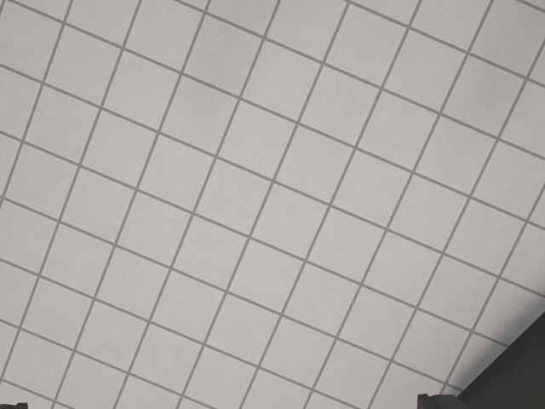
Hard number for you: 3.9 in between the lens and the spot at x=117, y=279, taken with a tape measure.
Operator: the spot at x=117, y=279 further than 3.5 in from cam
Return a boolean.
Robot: true
